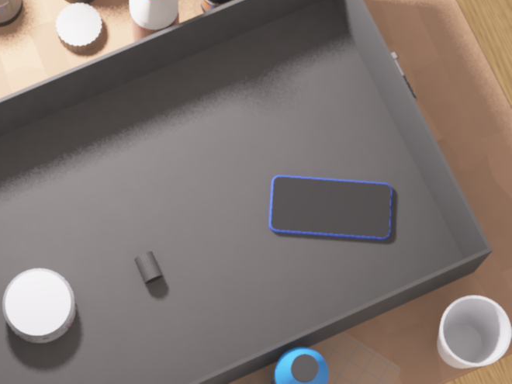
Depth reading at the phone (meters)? 1.85 m
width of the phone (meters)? 0.07 m
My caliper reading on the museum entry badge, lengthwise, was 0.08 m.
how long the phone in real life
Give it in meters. 0.15 m
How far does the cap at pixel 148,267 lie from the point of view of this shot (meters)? 1.81 m
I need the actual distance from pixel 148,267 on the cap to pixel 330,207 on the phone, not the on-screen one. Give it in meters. 0.24 m
